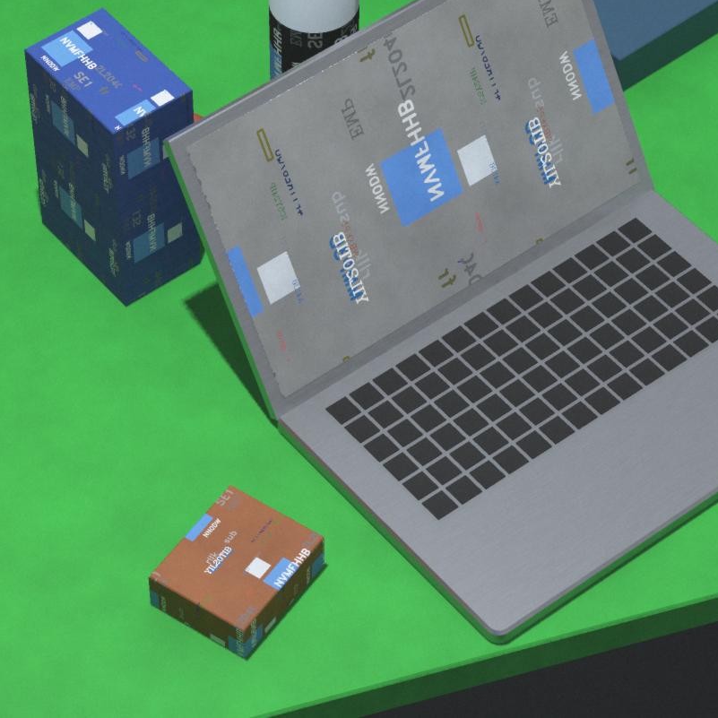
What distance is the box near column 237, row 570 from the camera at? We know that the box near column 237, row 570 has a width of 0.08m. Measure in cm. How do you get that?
Real span = 8.0 cm, as given
Edges: (190, 530), (284, 610)
Span in the image = √((284 − 190)² + (610 − 530)²) = 123 px
Focal length ≈ 3010 px
Distance = focal length × real span ÷ span in the image = 3010 × 8.0 ÷ 123 = 195.8 cm
